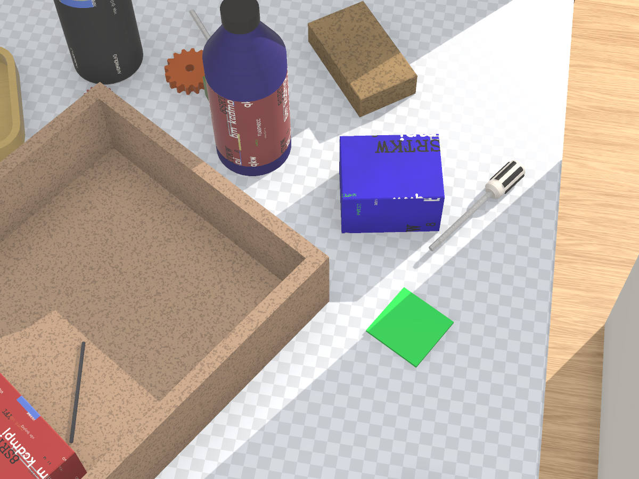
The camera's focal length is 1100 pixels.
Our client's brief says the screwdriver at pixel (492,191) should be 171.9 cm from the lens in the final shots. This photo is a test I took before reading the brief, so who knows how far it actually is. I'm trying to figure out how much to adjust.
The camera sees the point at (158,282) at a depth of 91.8 cm.
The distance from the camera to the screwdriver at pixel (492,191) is 94.7 cm.
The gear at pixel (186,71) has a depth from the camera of 102.2 cm.
